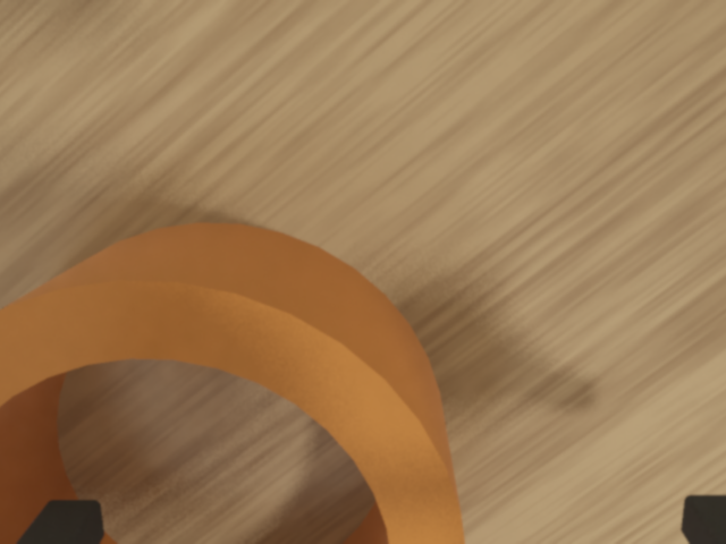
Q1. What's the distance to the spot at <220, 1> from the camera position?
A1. 14.6 centimetres

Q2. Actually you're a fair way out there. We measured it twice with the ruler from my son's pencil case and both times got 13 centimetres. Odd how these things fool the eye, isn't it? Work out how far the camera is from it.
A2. 13 centimetres

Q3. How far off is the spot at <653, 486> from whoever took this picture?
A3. 15.1 centimetres

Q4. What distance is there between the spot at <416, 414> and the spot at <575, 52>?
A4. 7.2 centimetres

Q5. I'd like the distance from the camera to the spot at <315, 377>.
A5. 10.1 centimetres

